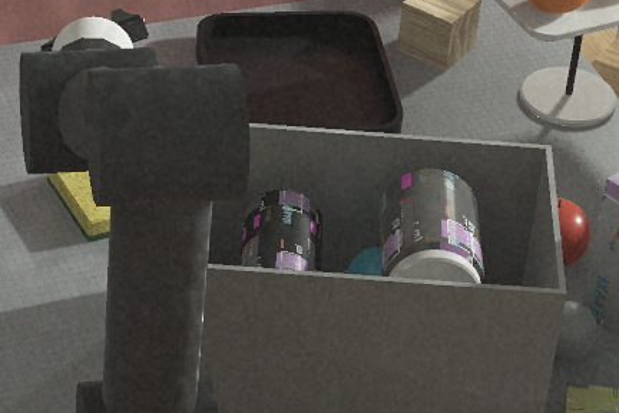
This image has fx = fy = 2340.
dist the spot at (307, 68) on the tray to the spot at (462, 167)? 0.39 metres
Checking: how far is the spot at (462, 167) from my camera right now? 2.04 metres
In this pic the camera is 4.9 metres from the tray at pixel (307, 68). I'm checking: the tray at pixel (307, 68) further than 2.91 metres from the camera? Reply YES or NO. YES
